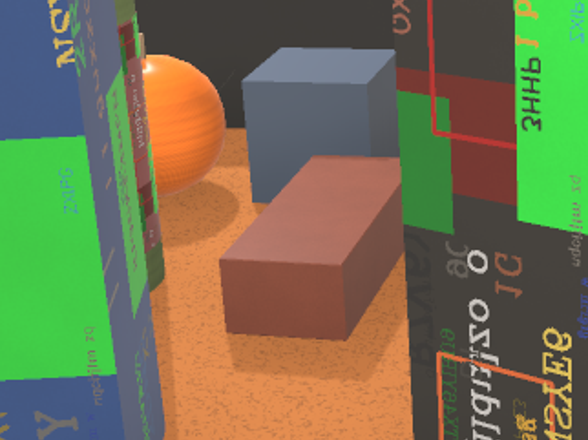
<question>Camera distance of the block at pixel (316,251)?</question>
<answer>50 centimeters</answer>
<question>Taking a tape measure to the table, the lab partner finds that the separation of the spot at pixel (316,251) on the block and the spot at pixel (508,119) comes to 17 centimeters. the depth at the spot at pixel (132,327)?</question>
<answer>43 centimeters</answer>
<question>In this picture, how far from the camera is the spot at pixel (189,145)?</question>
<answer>66 centimeters</answer>
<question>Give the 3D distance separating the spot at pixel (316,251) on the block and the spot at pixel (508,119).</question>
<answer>17 centimeters</answer>
